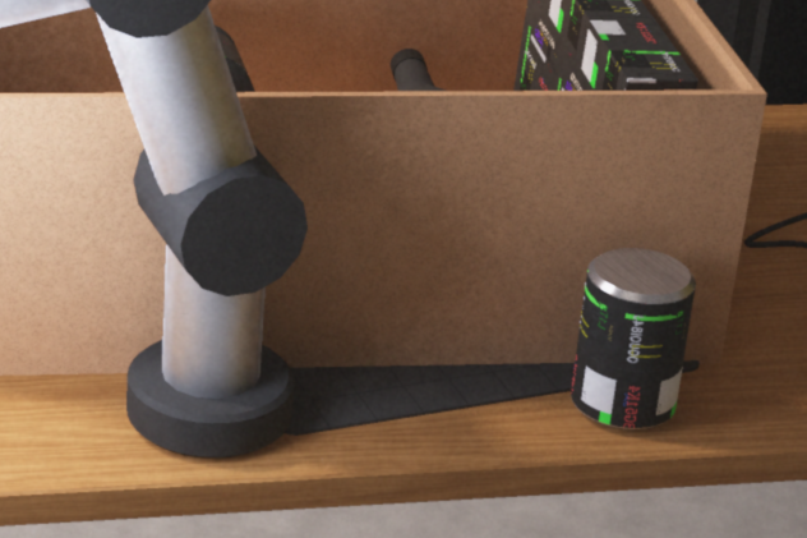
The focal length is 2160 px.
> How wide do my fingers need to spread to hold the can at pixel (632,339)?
7 centimeters
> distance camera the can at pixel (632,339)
148 centimeters
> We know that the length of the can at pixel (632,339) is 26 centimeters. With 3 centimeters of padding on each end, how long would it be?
32 centimeters
